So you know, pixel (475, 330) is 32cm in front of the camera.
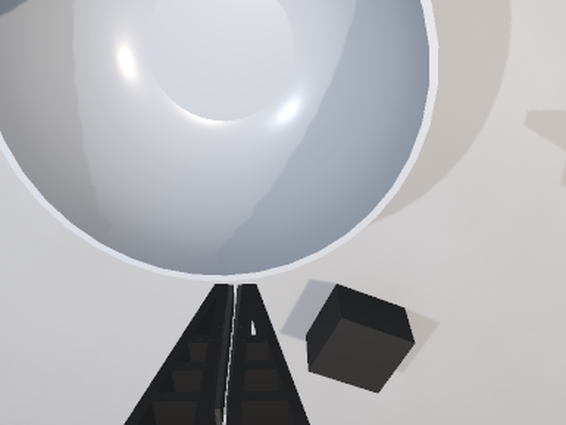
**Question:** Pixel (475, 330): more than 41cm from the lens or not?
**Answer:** no

